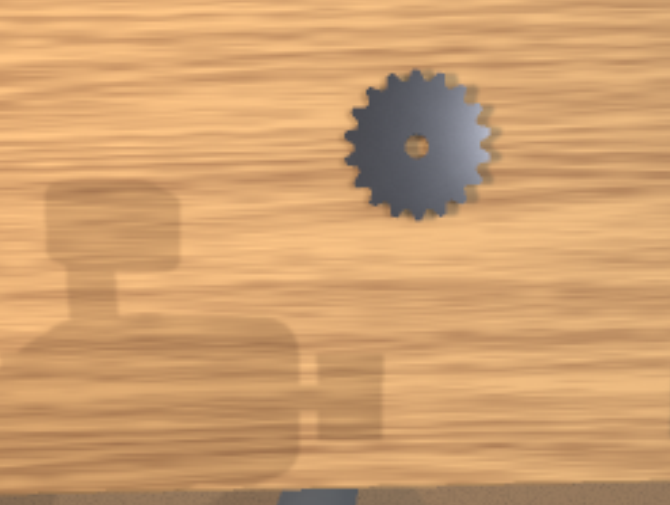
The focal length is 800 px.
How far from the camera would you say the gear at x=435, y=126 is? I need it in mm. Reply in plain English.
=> Its depth is about 305 millimetres.
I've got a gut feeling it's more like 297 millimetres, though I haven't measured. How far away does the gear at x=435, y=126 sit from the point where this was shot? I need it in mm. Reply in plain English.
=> 305 millimetres from the camera.
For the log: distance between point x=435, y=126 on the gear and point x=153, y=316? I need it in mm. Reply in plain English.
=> approx 136 millimetres
